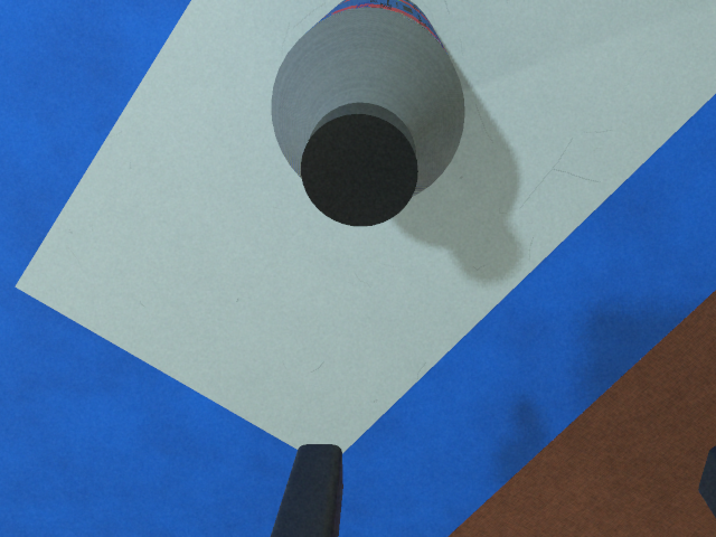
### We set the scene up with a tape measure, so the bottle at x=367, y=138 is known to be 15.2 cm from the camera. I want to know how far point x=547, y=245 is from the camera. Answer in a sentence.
It's 38.1 cm away.

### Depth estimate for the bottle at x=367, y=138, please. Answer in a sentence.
That's given as 15.2 cm.

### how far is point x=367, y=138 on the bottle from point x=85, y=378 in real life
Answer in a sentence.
I get 37.3 cm.

